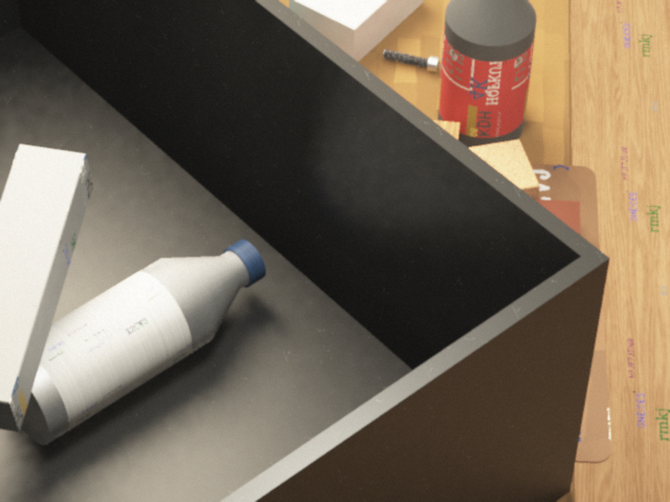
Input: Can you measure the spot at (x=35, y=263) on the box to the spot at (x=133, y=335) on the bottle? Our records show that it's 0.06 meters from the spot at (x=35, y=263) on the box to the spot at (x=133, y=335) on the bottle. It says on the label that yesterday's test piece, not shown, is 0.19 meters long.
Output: Using the given value, 0.06 meters.
